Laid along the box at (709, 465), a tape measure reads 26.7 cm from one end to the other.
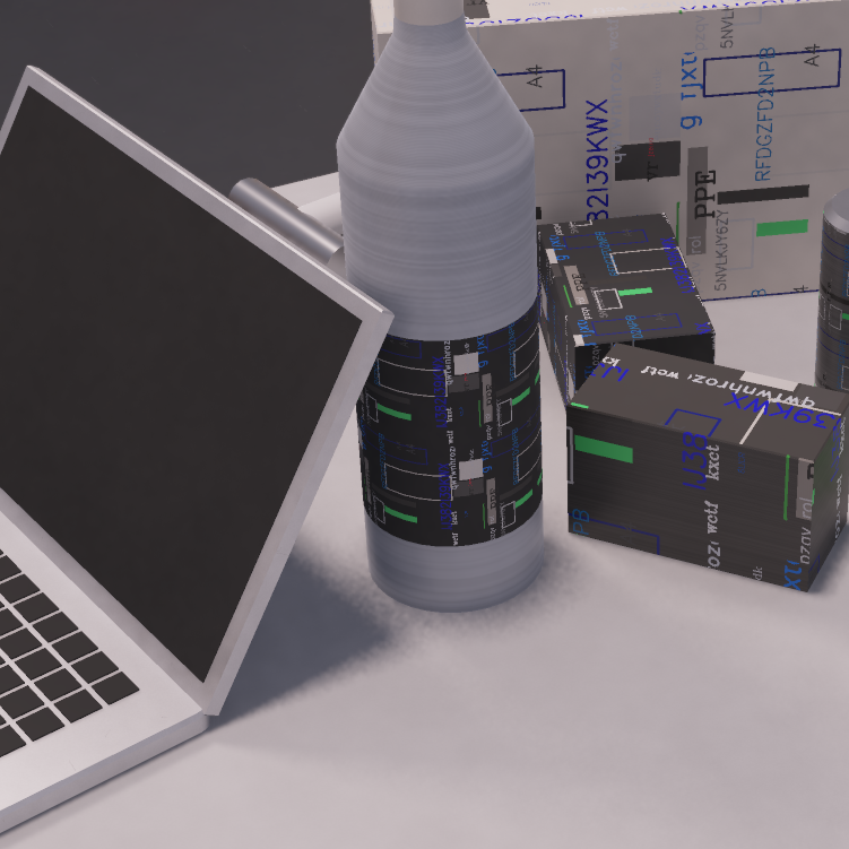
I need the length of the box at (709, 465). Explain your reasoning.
Actual size = 26.7 cm (from the question)
So the length is 26.7 cm.
